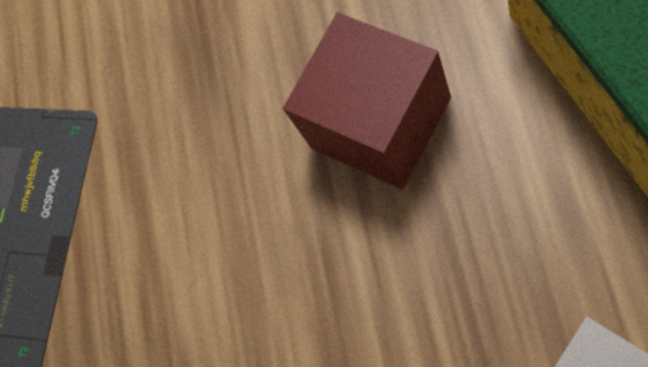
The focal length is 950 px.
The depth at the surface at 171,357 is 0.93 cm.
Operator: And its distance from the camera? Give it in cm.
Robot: It looks closer to 24 cm, so I'd double-check that 0.93 cm.
